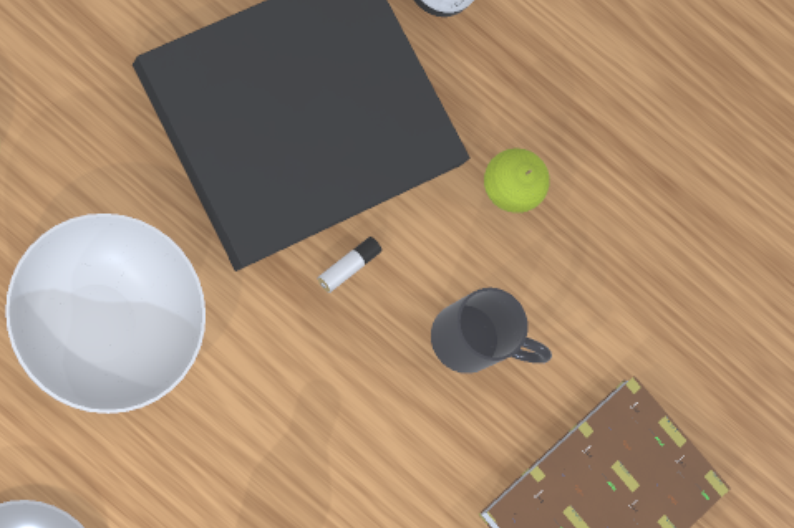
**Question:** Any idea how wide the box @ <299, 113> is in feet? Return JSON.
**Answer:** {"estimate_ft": 0.8}

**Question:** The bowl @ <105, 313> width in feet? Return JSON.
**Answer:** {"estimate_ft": 0.6}

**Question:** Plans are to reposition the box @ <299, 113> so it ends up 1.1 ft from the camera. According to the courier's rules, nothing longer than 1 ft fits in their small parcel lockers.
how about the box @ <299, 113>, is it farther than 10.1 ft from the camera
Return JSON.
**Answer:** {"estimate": false}

